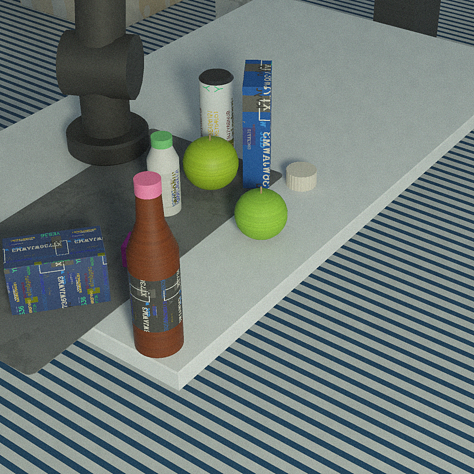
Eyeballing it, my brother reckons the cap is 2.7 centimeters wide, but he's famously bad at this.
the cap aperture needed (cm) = 4.5
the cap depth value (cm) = 142.7
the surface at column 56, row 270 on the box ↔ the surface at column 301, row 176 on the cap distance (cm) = 42.1
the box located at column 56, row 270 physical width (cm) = 12.3
